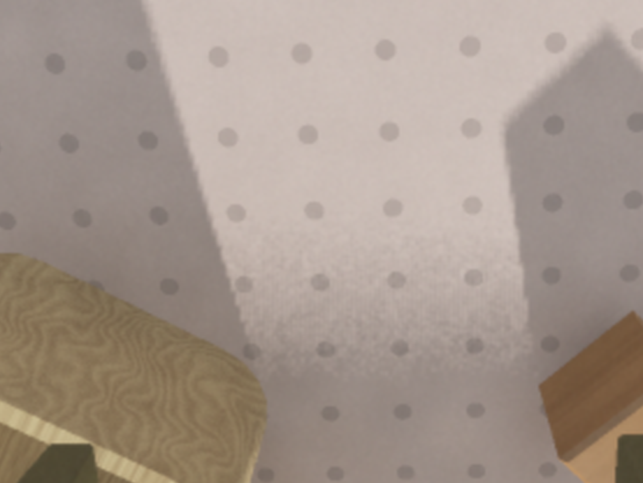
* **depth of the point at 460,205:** 198 mm.
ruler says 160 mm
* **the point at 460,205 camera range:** 160 mm.
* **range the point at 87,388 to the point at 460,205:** 81 mm.
